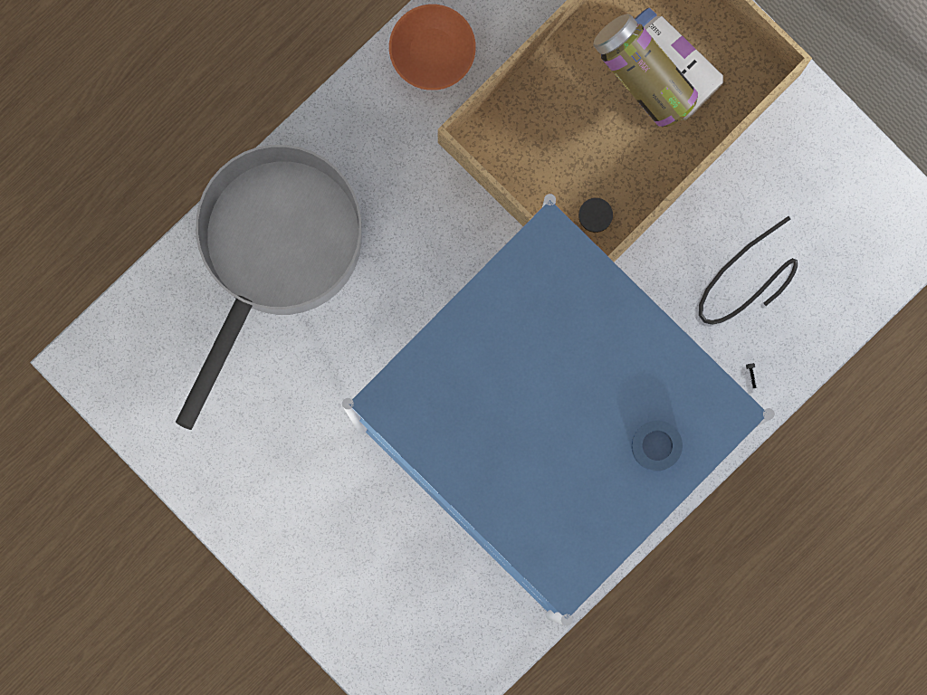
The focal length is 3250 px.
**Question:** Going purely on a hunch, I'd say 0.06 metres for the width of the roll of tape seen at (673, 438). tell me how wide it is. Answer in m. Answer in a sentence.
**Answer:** For the roll of tape seen at (673, 438), the width is 0.05 metres.

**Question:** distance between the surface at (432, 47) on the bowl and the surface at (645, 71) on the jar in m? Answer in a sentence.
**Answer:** The segment joining the surface at (432, 47) on the bowl and the surface at (645, 71) on the jar has a length of 0.3 metres.

